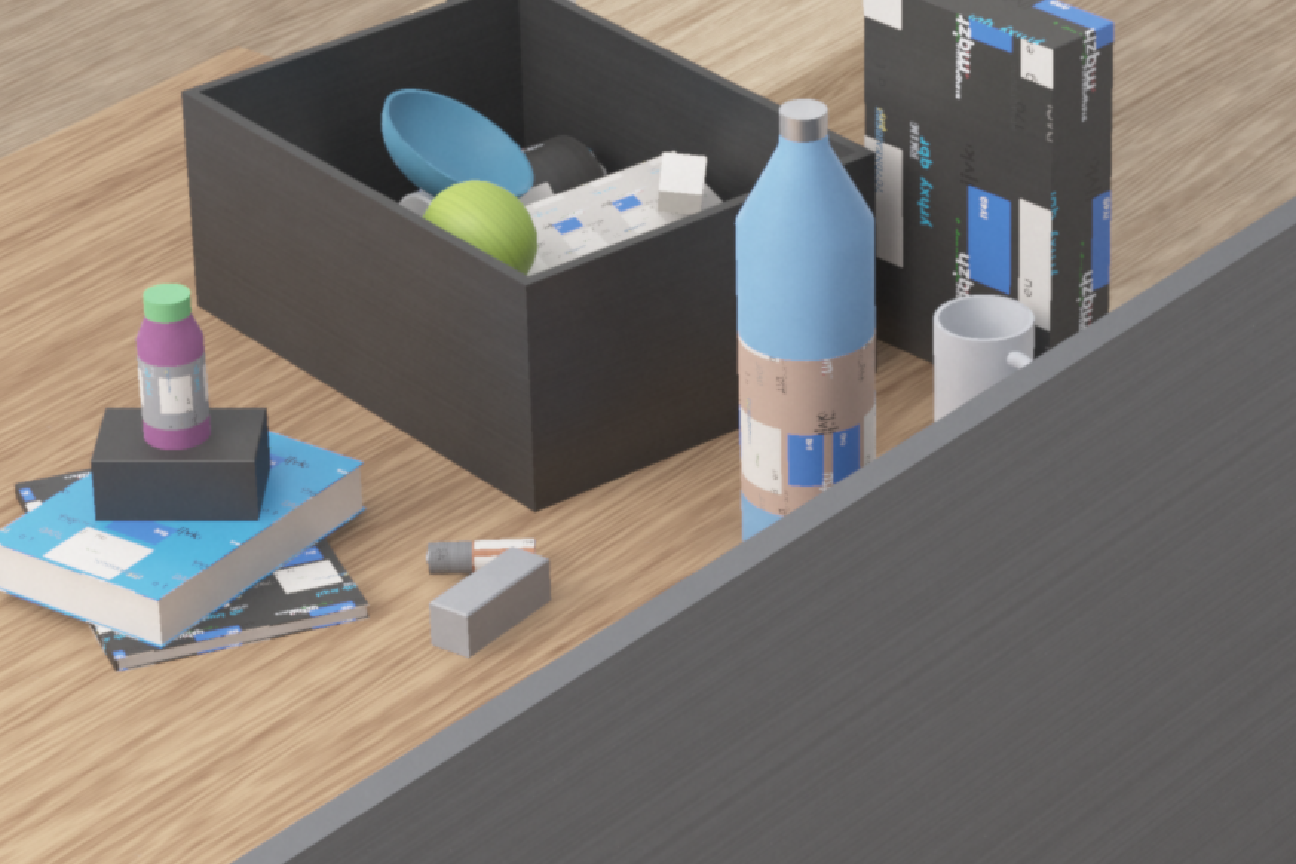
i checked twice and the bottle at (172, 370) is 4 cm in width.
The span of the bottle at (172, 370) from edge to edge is 4 cm.
